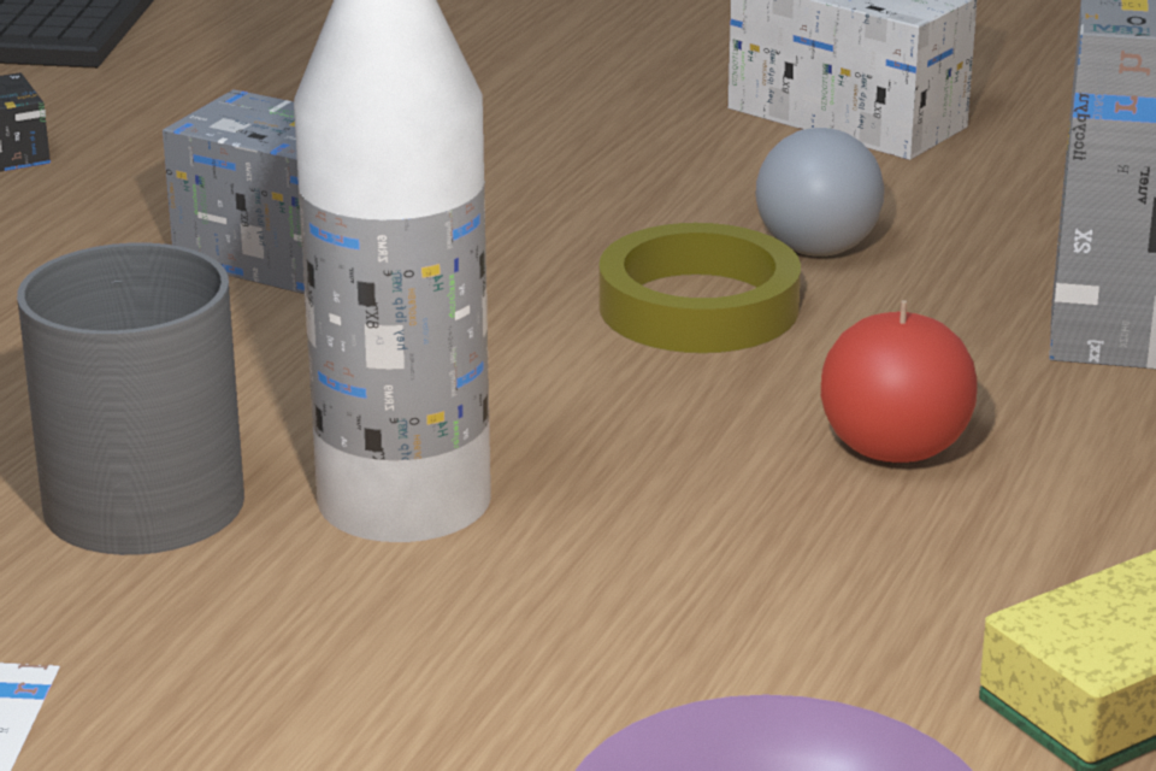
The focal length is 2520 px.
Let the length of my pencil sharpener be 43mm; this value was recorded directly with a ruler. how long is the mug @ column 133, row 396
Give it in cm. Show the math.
Distance from the camera ≈ 107.3 cm
Endpoints: (118, 243), (149, 553)
Size in the image = √((149 − 118)² + (553 − 243)²) = 312 px
True size = distance from the camera × size in the image / focal length = 107.3 × 312 / 2520 = 13.3 cm
